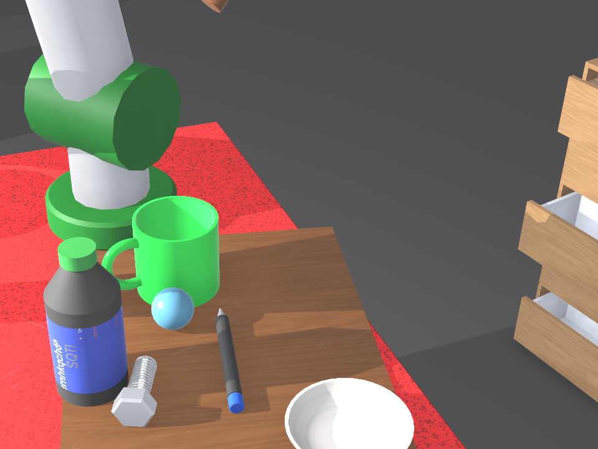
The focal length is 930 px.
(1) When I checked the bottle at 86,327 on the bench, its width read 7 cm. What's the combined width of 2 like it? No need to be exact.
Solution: 14 cm
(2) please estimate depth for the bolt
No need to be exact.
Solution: 89 cm
